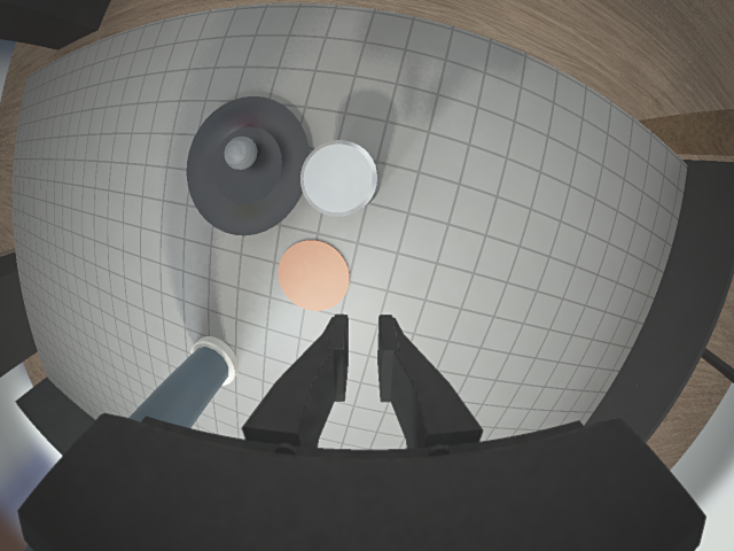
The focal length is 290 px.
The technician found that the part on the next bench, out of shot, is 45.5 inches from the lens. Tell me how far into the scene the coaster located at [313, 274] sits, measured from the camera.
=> 15 inches
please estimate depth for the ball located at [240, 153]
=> 11.9 inches
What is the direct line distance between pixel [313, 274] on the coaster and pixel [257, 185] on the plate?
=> 5.6 inches
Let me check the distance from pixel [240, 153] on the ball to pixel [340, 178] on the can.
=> 6.3 inches
